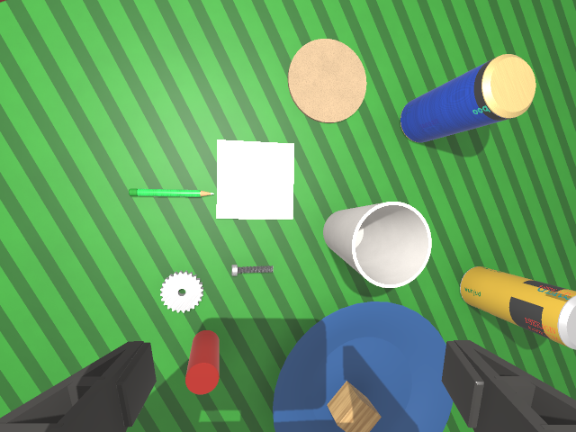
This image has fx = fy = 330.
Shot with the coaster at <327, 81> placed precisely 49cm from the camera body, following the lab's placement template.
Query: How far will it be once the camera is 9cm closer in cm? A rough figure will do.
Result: 40cm
